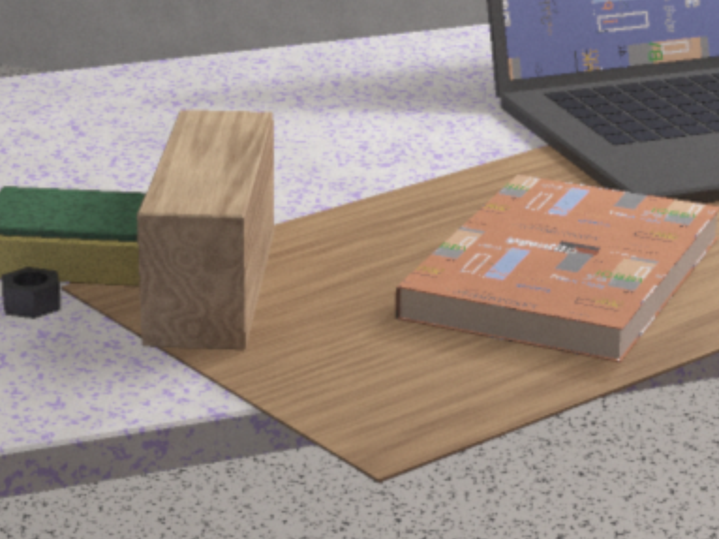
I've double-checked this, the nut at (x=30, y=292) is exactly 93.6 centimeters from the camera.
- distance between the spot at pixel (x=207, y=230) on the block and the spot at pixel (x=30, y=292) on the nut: 9.6 centimeters.
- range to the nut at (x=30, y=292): 93.6 centimeters.
